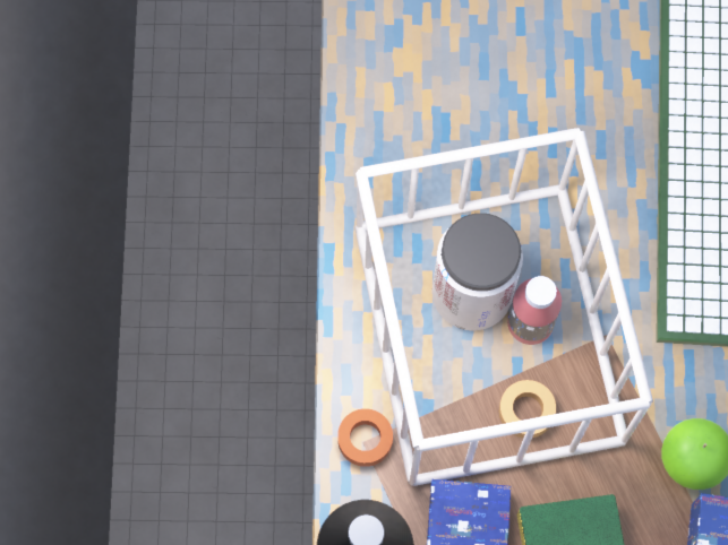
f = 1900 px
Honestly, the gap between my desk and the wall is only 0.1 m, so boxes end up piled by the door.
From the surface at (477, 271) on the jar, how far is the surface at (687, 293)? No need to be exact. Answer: 0.3 m
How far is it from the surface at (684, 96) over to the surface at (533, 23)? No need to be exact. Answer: 0.2 m
